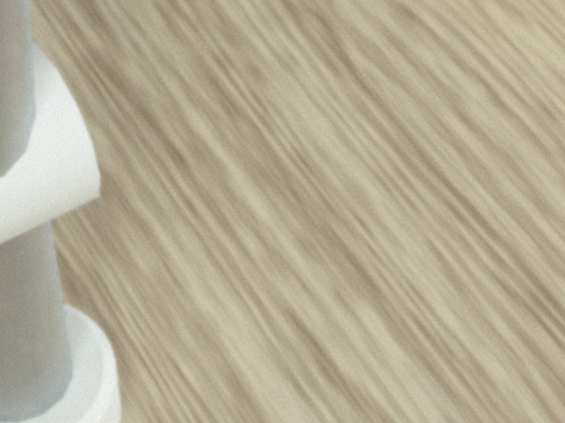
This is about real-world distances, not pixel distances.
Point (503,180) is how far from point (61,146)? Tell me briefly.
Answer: Estimated: 269 mm.
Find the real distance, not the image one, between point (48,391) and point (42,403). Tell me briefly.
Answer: Roughly 5 mm in a straight line.
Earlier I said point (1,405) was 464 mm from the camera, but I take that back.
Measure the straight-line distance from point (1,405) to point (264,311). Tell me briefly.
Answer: Somewhere around 125 mm.
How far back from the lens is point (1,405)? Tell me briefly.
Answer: Somewhere near 491 mm.
